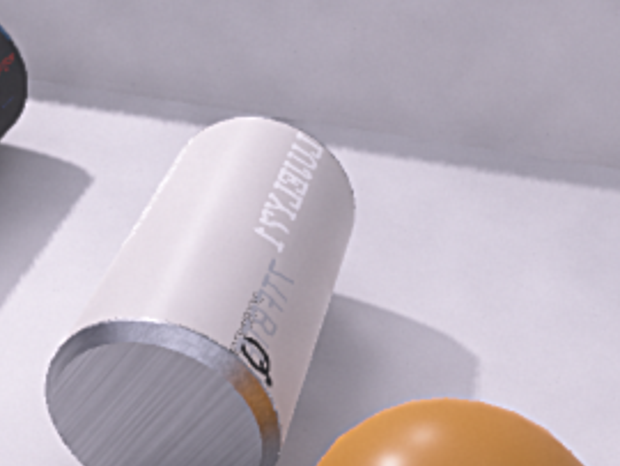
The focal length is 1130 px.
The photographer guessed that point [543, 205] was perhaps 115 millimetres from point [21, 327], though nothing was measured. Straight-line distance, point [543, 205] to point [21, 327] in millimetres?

about 216 millimetres

